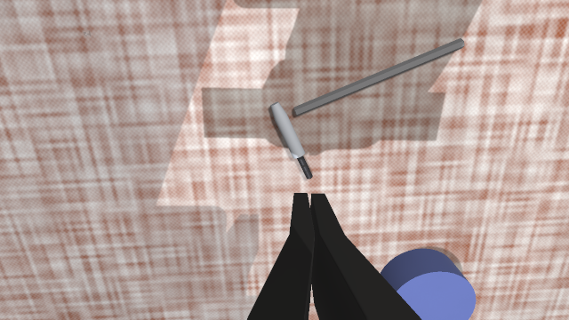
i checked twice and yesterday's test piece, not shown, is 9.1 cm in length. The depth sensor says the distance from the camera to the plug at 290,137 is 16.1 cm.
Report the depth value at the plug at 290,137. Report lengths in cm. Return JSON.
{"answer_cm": 16.1}

